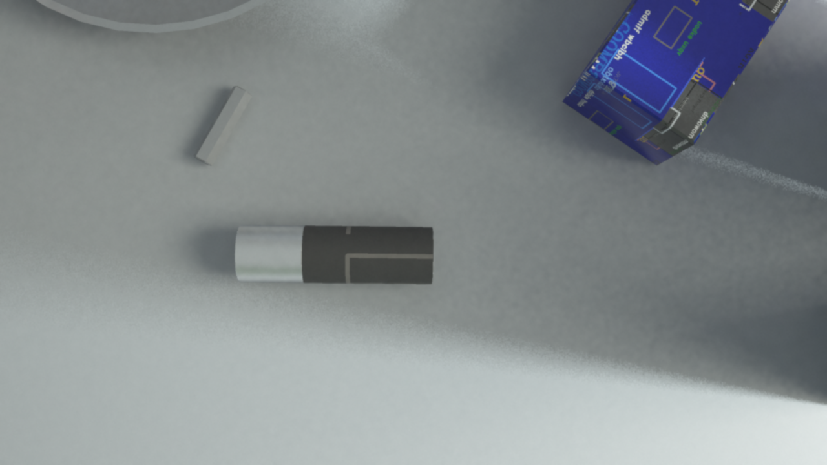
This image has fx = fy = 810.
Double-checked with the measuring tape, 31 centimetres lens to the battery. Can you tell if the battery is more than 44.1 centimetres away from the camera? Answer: no
